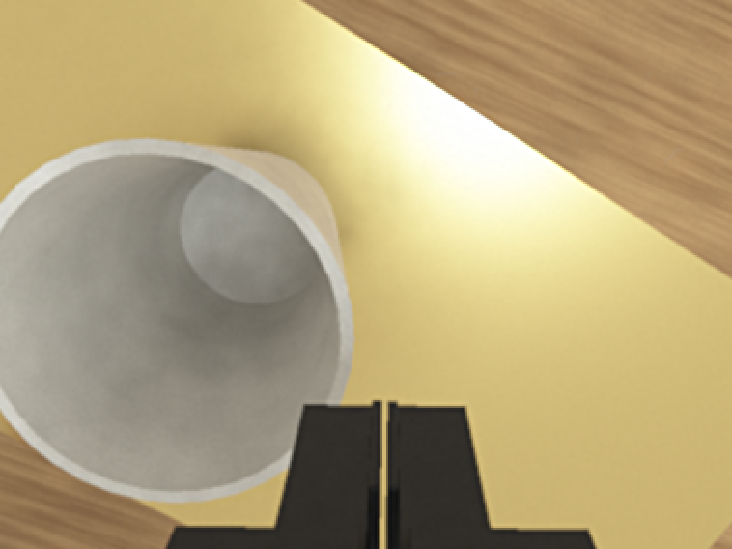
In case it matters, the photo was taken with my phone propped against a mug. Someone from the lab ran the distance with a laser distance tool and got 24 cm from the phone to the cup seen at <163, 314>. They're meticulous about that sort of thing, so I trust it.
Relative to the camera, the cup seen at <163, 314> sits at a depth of 24 cm.
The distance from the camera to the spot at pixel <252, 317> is 26 cm.
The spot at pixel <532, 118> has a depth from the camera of 26 cm.
